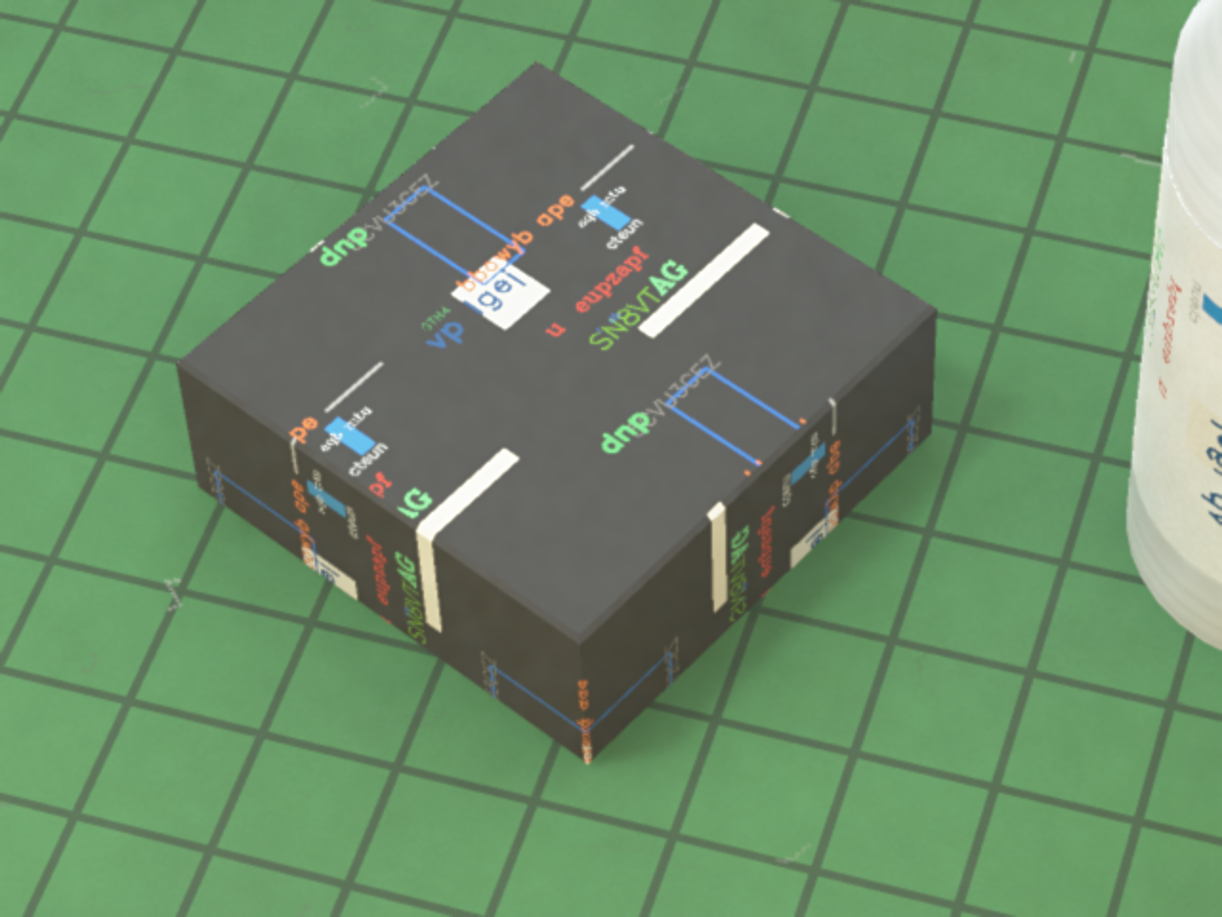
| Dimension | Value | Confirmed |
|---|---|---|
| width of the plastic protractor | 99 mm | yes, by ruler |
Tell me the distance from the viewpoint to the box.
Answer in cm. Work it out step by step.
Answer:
Actual size ≈ 8.2 cm
Edges: (333, 231), (797, 561)
Size in pixels = sqrt((797 - 333)^2 + (561 - 231)^2) = 569 px
Focal length ≈ 4100 px
Distance = focal length * actual size / size in pixels = 4100 * 8.2 / 569 = 59.1 cm
